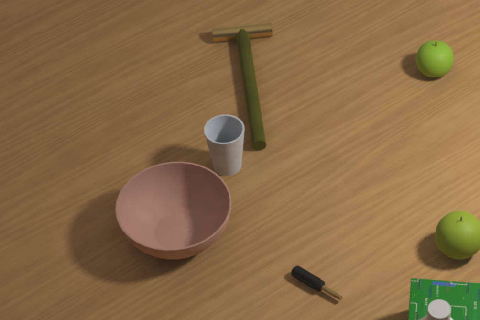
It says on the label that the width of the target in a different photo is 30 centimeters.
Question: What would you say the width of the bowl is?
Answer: The bowl has a width of 19 centimeters.

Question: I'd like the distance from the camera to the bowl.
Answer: In camera coordinates, the bowl has a depth of 234 centimeters.

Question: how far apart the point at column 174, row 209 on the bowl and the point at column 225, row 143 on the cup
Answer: Measured in 3D, the distance from the point at column 174, row 209 on the bowl to the point at column 225, row 143 on the cup is 14 centimeters.

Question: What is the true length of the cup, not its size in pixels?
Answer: Along its longest axis, the cup measures 10 centimeters.

